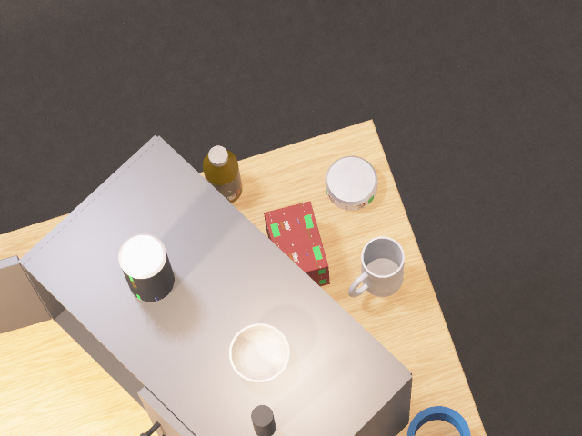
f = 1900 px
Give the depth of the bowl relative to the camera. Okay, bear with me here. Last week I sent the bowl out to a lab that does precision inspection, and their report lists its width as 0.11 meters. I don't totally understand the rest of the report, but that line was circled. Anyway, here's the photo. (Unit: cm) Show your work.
Physical size ~ 11.0 cm (from the question)
Endpoints: (229, 352), (289, 352)
Size in pixels = 289 - 229 = 60 px
Depth = focal length * physical size / size in pixels = 1900 * 11.0 / 60 = 348.3 cm
